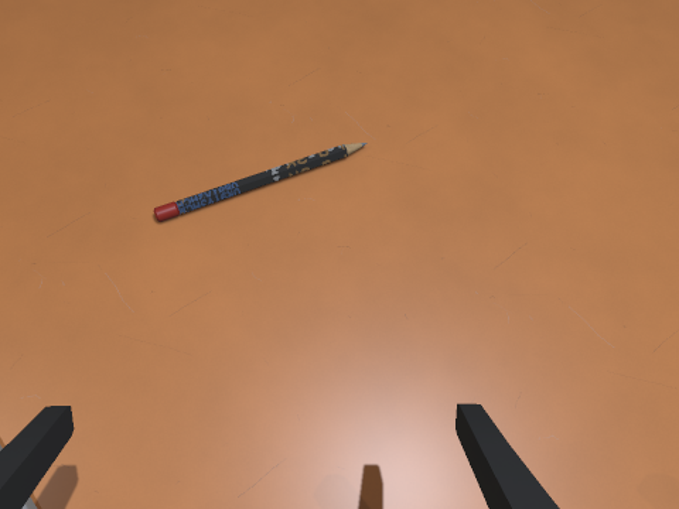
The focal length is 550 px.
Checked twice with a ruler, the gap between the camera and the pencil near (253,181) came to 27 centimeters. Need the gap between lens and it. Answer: 27 centimeters
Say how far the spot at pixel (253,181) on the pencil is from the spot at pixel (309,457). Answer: 13.2 centimeters
